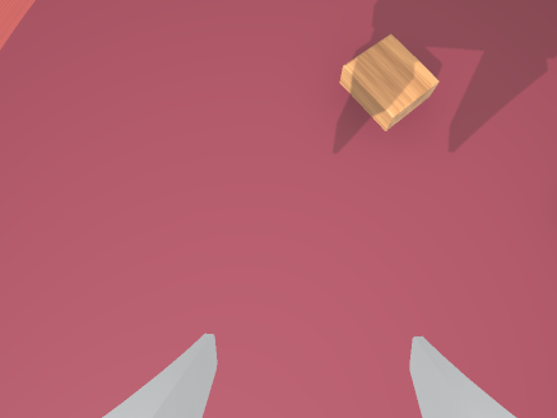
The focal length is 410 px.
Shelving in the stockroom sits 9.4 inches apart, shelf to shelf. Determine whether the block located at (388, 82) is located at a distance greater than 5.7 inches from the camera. yes
